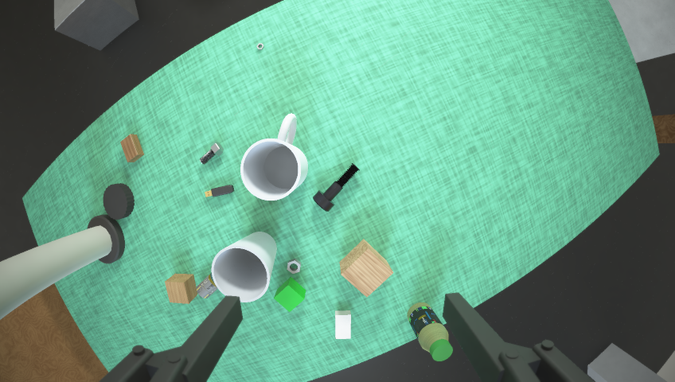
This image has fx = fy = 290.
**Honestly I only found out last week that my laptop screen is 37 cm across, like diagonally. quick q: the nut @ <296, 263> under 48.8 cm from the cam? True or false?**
True.

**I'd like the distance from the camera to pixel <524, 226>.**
Depth: 44.2 cm.

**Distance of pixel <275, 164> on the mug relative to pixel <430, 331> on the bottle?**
About 32.7 cm apart.

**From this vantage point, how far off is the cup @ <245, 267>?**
It's about 39.7 cm away.

